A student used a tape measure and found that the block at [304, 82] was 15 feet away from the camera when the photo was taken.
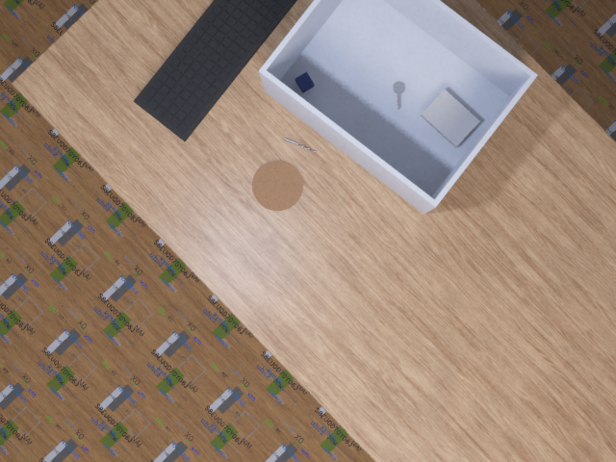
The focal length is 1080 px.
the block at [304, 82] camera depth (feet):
15
